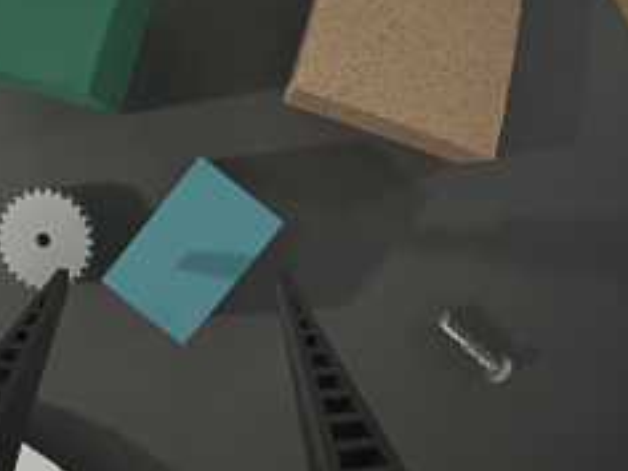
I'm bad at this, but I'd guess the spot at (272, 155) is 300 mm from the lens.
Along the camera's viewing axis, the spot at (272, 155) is 226 mm out.
